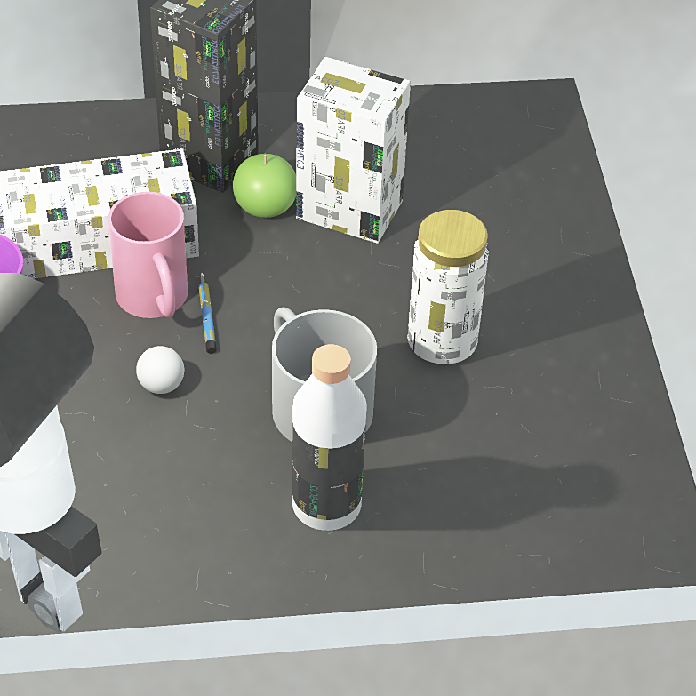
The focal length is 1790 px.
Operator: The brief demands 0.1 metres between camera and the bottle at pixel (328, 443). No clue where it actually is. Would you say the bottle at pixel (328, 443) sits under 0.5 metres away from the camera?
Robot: nope
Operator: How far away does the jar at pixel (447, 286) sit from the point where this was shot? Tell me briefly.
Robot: Seen from the camera, the jar at pixel (447, 286) lies at a depth of 1.56 metres.
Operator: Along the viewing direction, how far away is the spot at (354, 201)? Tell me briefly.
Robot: The spot at (354, 201) has a depth from the camera of 1.72 metres.
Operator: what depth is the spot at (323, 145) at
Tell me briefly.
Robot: The spot at (323, 145) has a depth from the camera of 1.68 metres.
